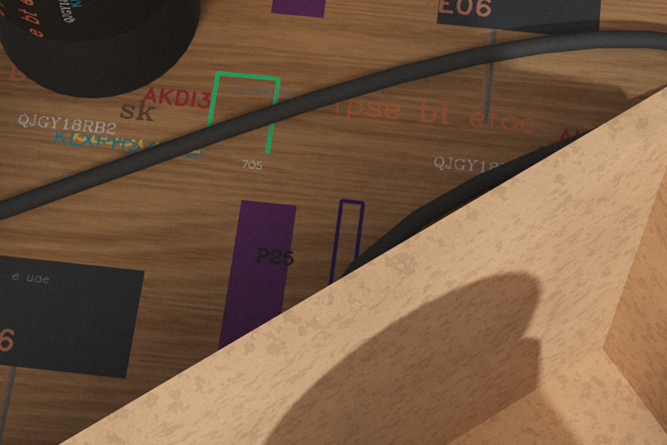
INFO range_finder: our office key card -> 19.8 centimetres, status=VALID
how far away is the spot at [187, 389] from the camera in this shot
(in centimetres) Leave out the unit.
42.2
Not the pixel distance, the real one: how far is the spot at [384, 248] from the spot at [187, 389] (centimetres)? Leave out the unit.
20.3
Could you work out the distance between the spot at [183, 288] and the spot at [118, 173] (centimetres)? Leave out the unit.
4.8
